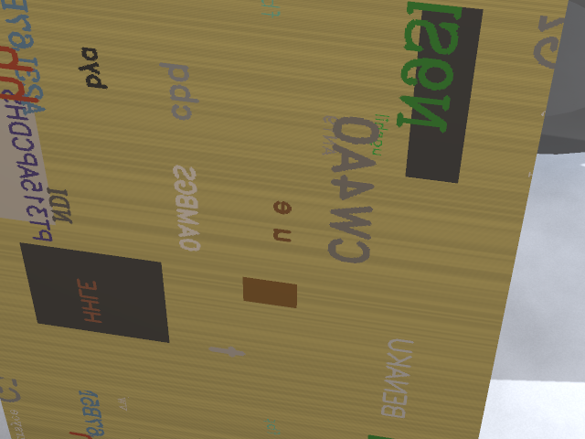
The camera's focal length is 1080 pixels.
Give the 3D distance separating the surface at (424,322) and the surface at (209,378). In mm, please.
Around 87 mm.
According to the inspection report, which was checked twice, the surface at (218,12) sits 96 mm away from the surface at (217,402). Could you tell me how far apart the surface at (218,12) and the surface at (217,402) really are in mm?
I get 96 mm.
